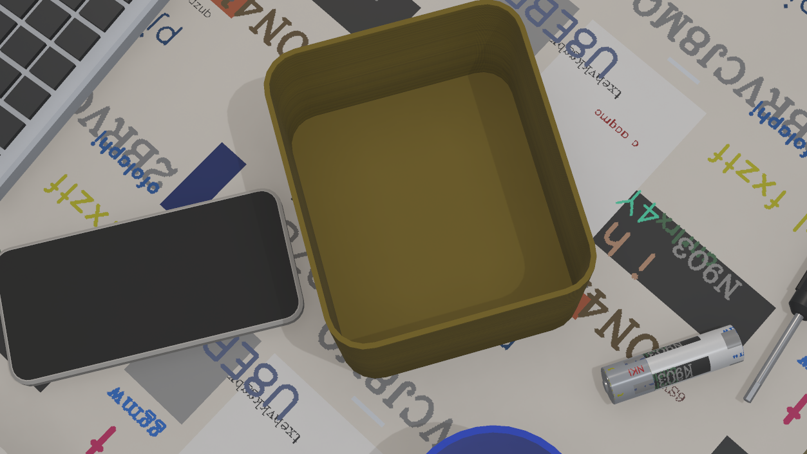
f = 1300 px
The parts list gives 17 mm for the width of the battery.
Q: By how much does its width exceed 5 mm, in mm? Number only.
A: 12
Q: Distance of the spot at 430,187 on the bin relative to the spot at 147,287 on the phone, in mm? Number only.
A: 138
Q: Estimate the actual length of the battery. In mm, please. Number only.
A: 64
